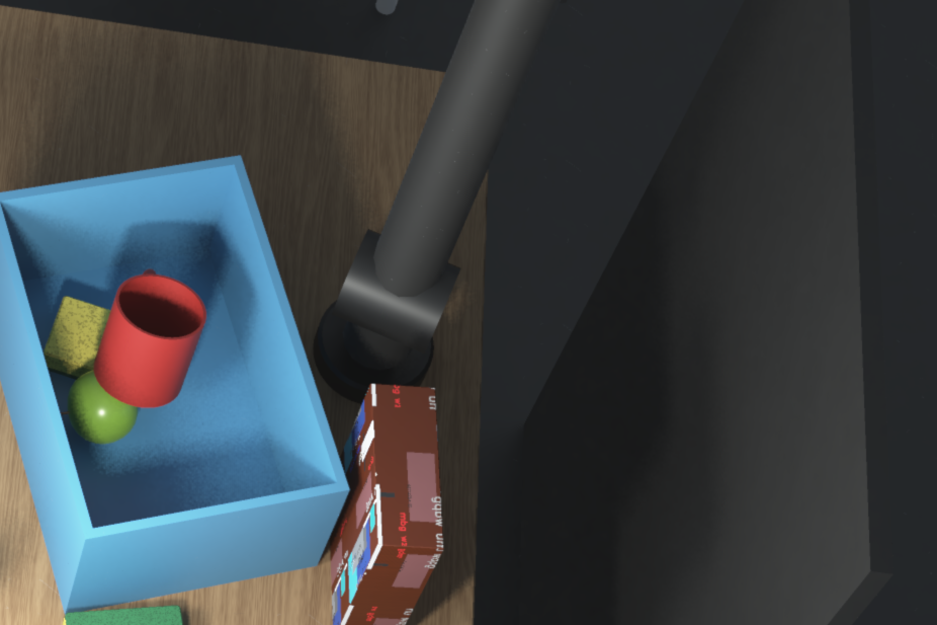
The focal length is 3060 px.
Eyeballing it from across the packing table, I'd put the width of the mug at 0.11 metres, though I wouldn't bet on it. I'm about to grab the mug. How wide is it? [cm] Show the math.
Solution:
Distance from the camera ≈ 296.1 cm
Edges: (107, 325), (192, 354)
Span in pixels = sqrt((192 - 107)^2 + (354 - 325)^2) = 90 px
Actual span = distance from the camera * span in pixels / focal length = 296.1 * 90 / 3060 = 8.7 cm
